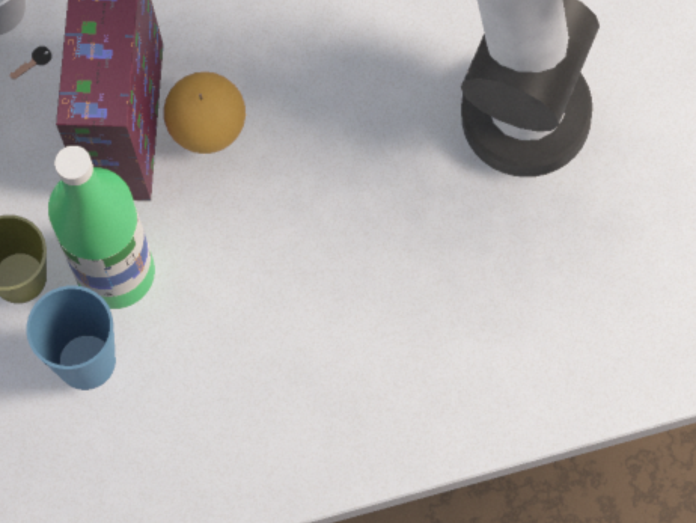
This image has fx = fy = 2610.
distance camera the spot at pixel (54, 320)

Approximately 2.4 m

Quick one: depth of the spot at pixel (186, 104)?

Approximately 2.5 m

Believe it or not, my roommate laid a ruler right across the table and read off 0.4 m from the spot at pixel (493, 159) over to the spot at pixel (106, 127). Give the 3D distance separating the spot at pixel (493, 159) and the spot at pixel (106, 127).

0.4 m

